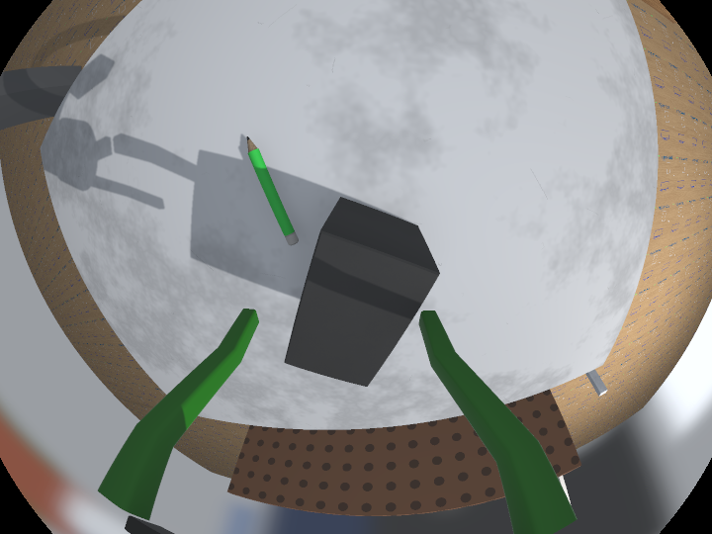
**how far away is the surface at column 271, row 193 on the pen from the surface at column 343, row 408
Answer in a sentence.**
They're about 28.1 cm apart.

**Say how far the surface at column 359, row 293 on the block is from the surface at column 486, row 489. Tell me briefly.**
About 54.8 cm, straight-line.

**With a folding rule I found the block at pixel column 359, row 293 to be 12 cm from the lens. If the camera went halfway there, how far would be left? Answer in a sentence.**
That comes to 6 cm.

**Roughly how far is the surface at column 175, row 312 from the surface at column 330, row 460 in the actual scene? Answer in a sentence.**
I get 49 cm.

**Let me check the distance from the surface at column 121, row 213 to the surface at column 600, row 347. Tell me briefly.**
Straight line: 63.7 cm.

